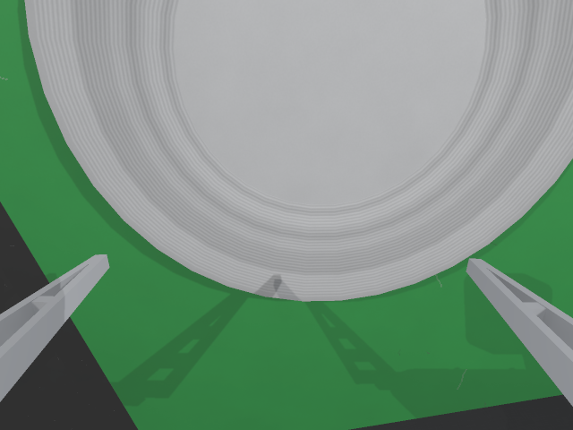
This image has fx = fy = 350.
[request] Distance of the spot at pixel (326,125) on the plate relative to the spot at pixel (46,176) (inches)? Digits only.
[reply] 5.7
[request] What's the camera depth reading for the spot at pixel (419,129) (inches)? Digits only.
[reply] 6.8
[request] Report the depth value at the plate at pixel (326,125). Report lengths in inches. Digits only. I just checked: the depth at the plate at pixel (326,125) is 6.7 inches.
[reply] 6.7
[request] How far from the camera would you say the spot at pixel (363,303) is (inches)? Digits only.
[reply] 8.8
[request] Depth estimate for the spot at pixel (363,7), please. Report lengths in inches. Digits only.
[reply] 5.9
